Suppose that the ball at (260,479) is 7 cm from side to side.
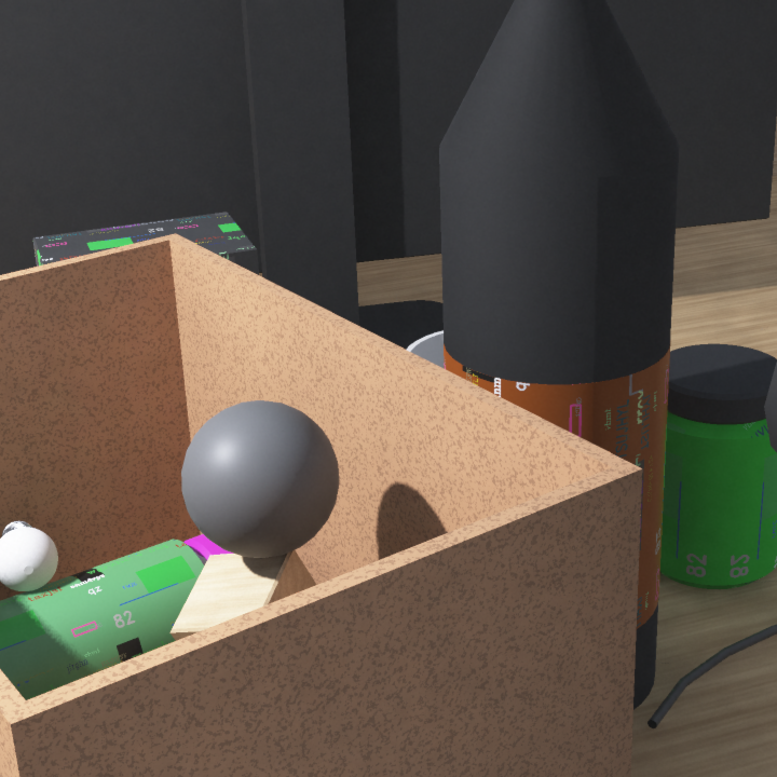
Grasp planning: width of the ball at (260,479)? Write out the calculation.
Actual size = 7.0 cm (from the question)
Answer: 7.0 cm
